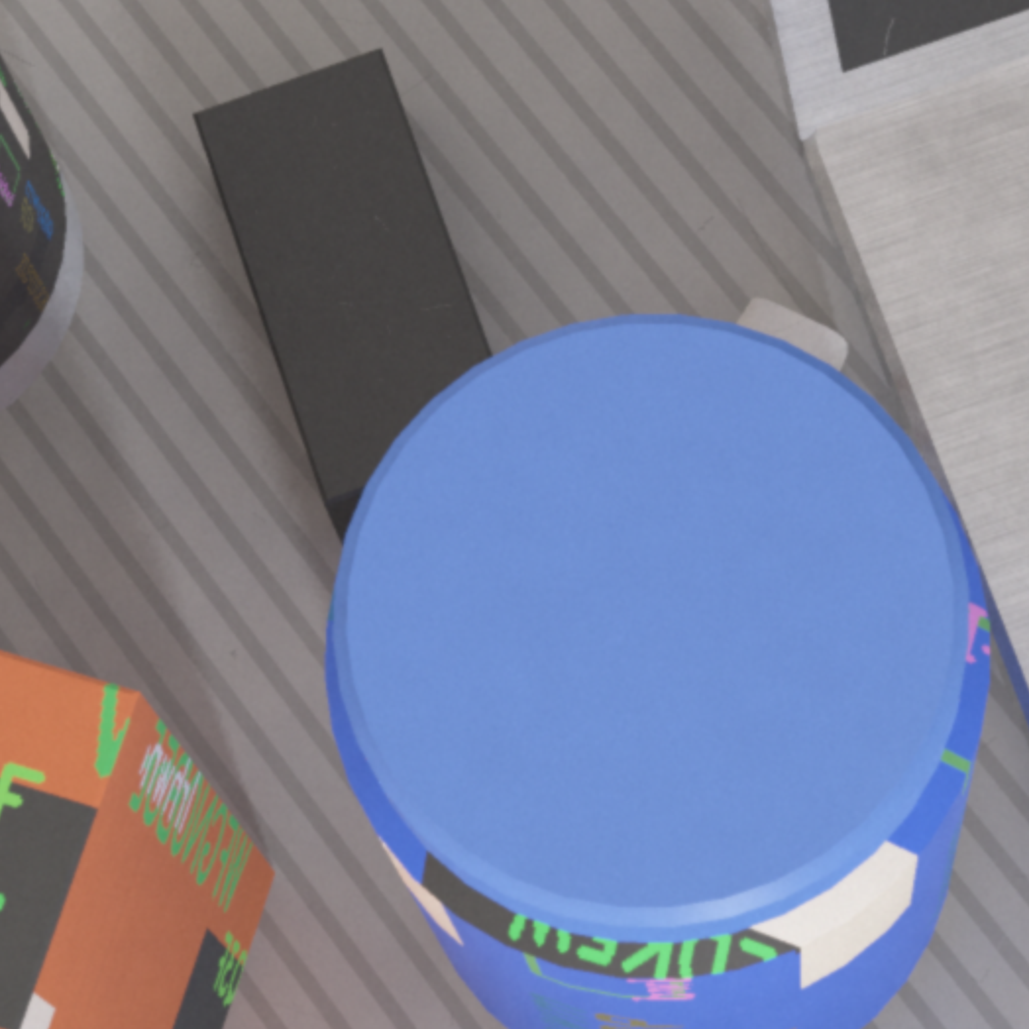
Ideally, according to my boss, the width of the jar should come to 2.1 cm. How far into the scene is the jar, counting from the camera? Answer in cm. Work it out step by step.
Real size: about 8.4 cm
Endpoints: (391, 859), (963, 530)
Size in pixels = sqrt((963 - 391)^2 + (859 - 530)^2) = 660 px
Focal length: about 3450 px
Distance = focal length * real size / size in pixels = 3450 * 8.4 / 660 = 43.9 cm
